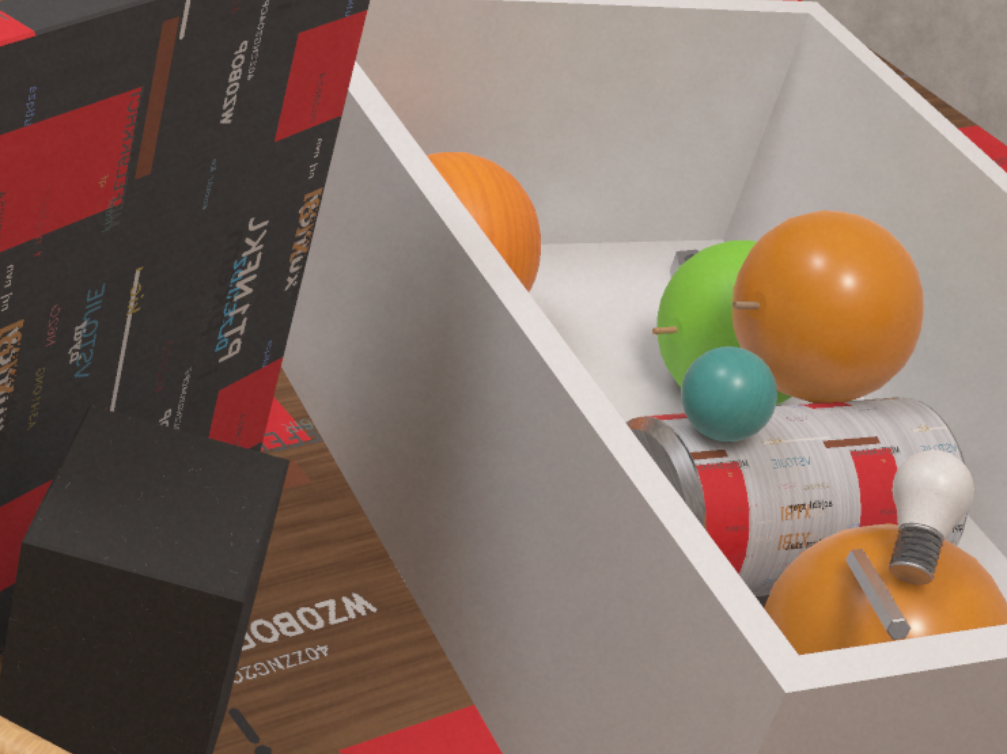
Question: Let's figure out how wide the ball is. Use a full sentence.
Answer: The true width of the ball is 1.2 inches.

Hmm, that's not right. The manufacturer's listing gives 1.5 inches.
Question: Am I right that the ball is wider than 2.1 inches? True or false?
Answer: false

